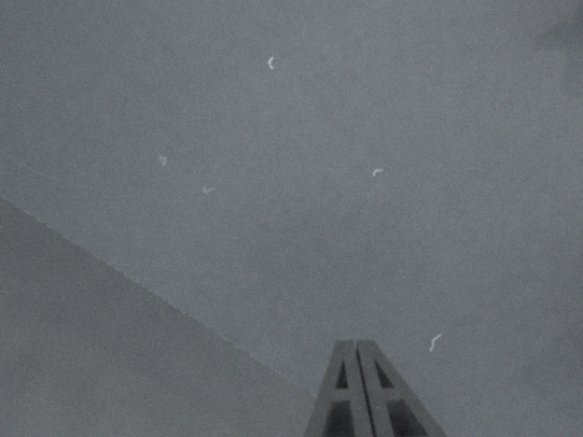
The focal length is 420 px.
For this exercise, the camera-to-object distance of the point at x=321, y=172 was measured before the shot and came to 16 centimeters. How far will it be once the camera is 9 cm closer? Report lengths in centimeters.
7 cm
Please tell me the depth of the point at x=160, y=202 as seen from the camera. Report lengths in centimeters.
around 16.7 cm
